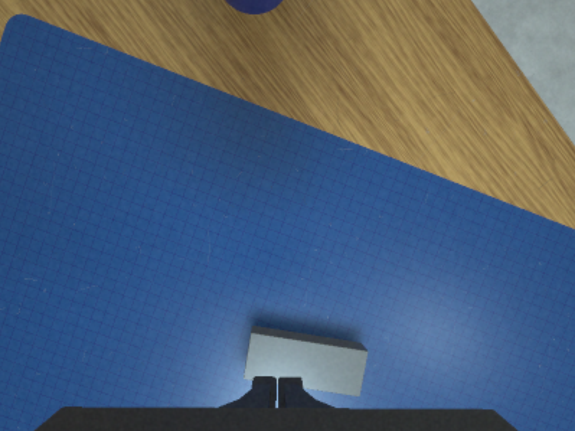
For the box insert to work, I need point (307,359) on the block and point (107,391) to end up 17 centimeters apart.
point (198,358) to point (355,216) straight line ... 17 centimeters.
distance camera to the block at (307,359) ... 26.4 centimeters.
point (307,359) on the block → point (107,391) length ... 16.4 centimeters.
